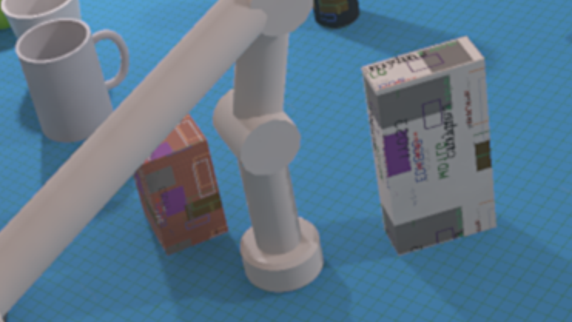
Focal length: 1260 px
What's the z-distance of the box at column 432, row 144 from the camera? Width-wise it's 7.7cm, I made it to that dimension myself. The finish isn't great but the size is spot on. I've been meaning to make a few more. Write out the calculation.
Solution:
Actual span ≈ 7.7 cm (from the question)
Edges: (373, 154), (489, 138)
Span in pixels = sqrt((489 - 373)^2 + (154 - 138)^2) = 117 px
Depth = focal length * actual span / span in pixels = 1260 * 7.7 / 117 = 82.9 cm
